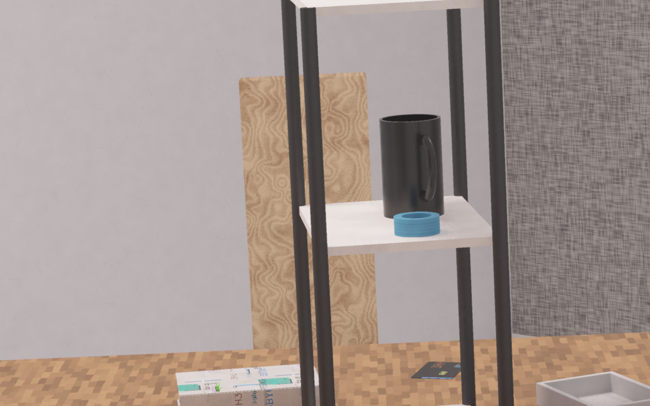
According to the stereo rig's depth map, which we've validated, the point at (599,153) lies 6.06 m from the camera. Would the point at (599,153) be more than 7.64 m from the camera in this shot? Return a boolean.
False
